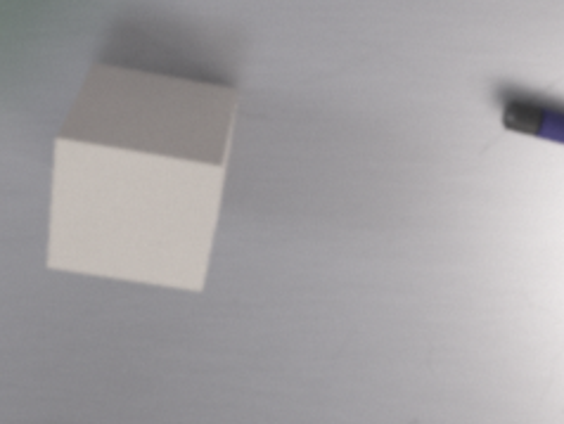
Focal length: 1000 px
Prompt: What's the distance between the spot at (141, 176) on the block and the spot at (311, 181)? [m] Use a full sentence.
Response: Measured point to point, the spot at (141, 176) on the block and the spot at (311, 181) are 0.055 m apart.

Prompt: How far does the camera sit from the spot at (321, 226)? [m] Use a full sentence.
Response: Seen from the camera, the spot at (321, 226) lies at a depth of 0.268 m.

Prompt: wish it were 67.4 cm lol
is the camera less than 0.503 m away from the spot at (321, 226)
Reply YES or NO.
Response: YES

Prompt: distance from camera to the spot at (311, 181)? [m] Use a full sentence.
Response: Along the camera's viewing axis, the spot at (311, 181) is 0.26 m out.

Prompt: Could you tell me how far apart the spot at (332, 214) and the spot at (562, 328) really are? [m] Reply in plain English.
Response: Straight-line distance, the spot at (332, 214) to the spot at (562, 328): 0.077 m.

